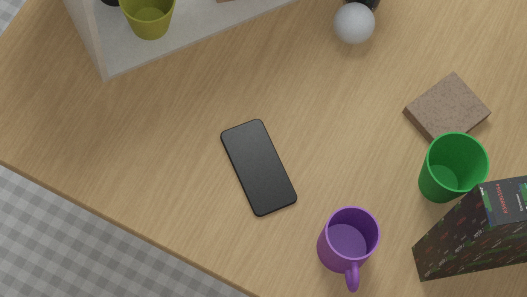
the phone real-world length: 0.15 m
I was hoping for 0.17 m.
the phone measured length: 0.15 m
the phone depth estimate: 1.26 m
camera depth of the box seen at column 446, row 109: 1.3 m
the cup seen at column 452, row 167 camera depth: 1.28 m
